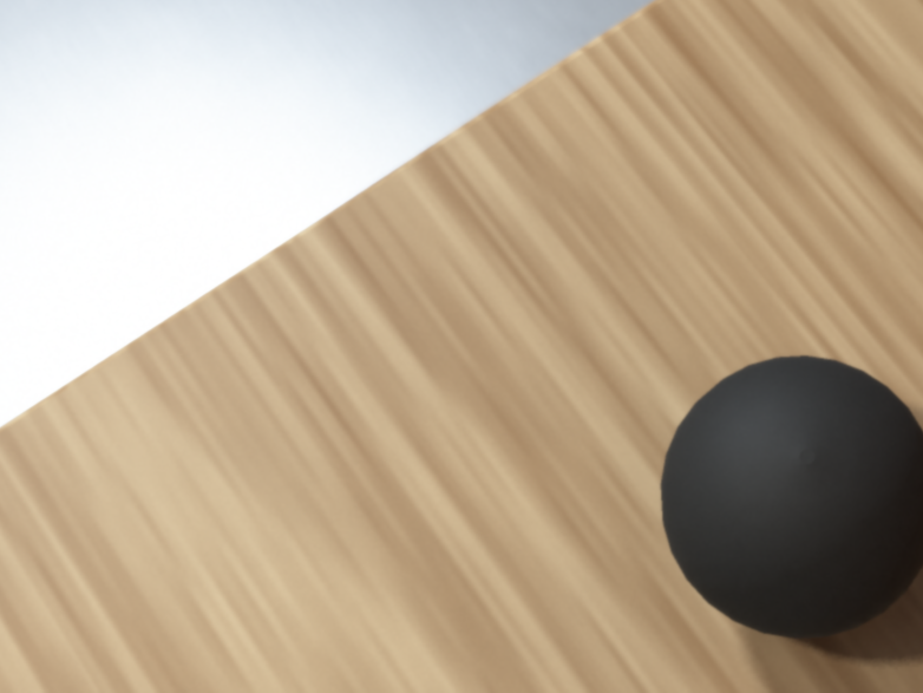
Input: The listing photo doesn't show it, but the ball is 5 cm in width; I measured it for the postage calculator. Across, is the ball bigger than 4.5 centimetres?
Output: yes
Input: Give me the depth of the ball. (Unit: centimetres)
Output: 34.5 centimetres.
